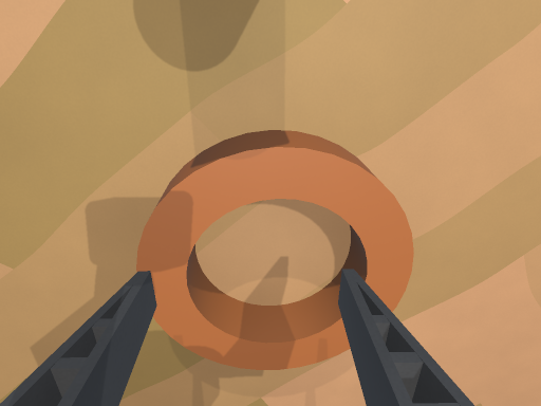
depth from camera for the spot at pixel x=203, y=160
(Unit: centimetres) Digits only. 11.8
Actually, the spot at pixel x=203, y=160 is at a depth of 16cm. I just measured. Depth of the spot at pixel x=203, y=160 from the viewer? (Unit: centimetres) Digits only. 16
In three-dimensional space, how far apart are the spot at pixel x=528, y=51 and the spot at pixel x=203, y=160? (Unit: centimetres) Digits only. 17.8
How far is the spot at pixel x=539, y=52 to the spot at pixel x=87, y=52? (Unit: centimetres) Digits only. 23
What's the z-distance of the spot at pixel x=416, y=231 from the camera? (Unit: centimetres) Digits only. 21.2
